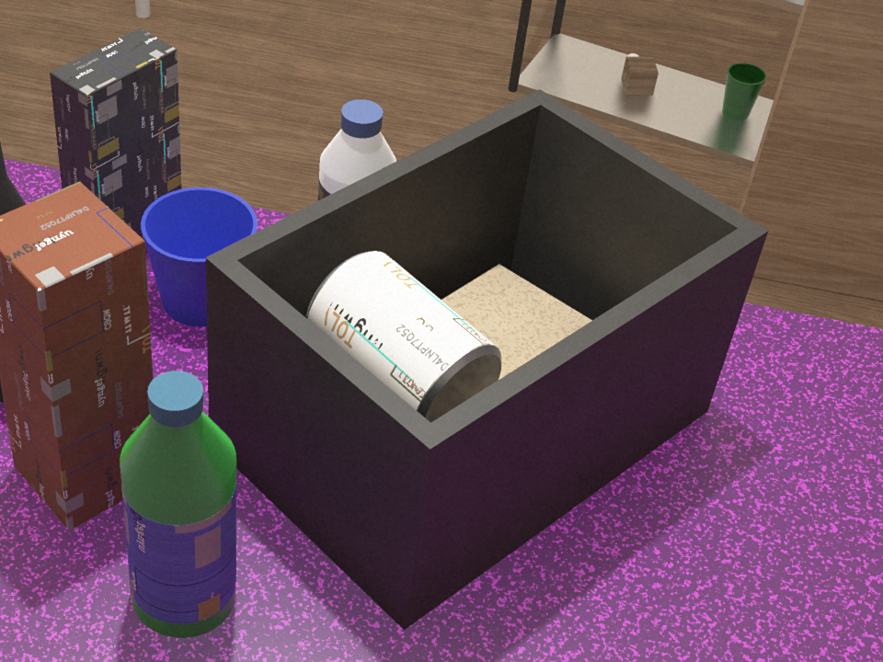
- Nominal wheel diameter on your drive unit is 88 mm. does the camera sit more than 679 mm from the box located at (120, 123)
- yep
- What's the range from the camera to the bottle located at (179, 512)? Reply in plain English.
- It's roughly 796 mm from the lens.
